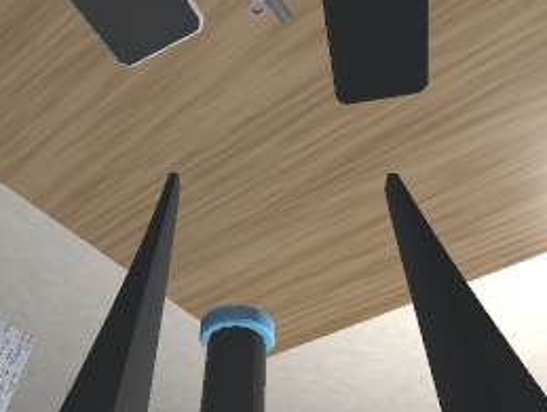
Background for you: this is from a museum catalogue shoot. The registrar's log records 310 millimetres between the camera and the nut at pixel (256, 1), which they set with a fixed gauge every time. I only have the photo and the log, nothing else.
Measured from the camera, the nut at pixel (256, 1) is 310 millimetres away.
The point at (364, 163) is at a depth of 424 millimetres.
